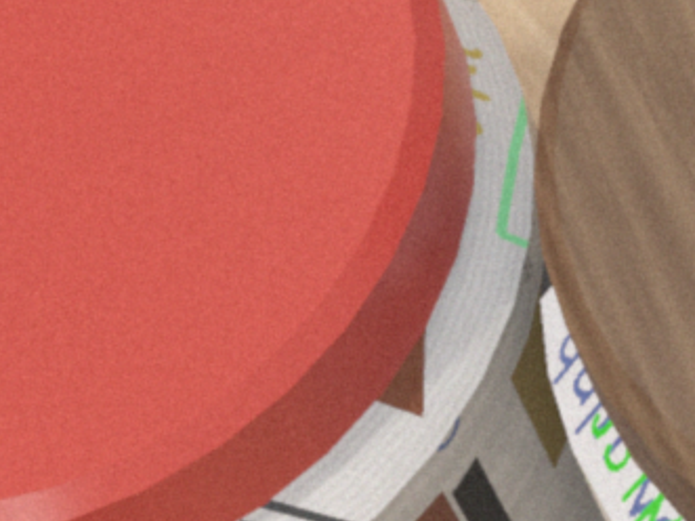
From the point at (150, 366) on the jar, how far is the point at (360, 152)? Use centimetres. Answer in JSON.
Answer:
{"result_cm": 2.4}
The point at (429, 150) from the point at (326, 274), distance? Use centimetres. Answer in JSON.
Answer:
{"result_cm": 1.4}
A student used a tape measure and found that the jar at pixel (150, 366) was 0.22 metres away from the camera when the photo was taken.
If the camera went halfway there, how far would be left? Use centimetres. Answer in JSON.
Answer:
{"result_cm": 11}
